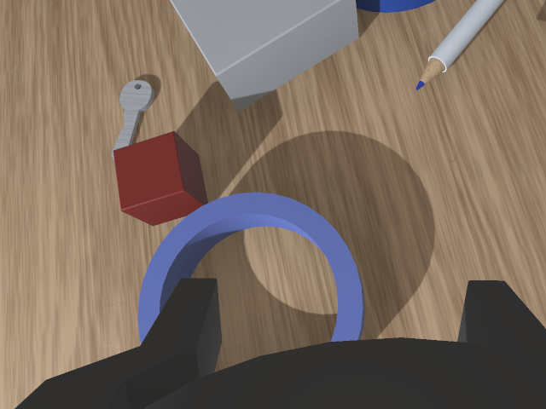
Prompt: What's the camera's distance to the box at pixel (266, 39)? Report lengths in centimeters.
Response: 20.8 cm

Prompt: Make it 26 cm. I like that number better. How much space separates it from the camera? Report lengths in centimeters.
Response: 20.8 cm

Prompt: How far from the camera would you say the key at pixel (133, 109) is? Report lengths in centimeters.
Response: 25.4 cm

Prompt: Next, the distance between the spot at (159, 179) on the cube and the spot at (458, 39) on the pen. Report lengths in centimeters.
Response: 15.5 cm

